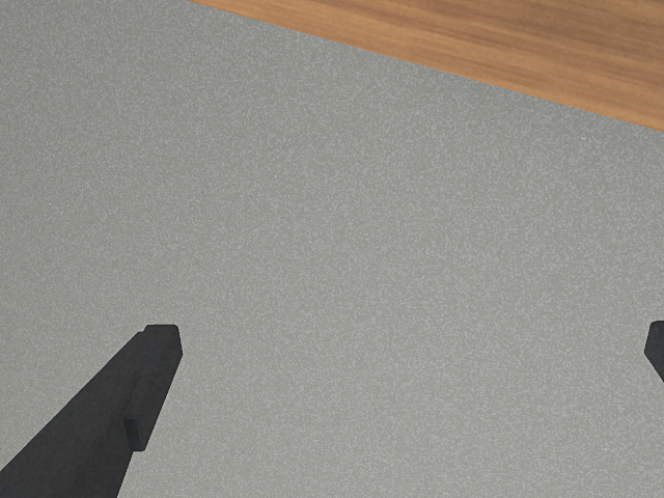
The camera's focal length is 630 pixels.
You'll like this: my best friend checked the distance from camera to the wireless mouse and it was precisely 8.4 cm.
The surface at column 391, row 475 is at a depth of 36.4 cm.
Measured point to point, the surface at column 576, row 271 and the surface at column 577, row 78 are 9.2 cm apart.
